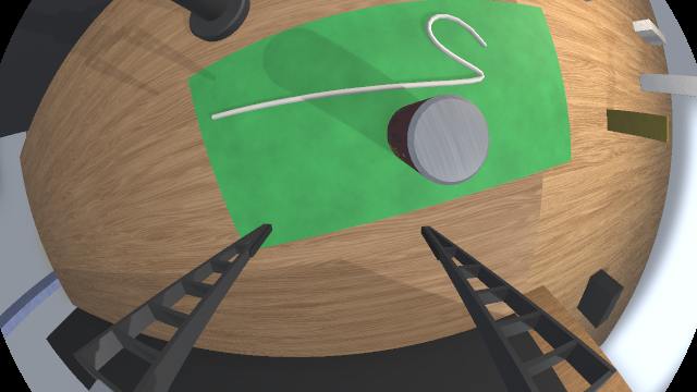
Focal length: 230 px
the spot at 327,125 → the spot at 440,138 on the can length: 14.6 cm
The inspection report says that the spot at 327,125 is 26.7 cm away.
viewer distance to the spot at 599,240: 108.7 cm
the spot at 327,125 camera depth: 26.7 cm
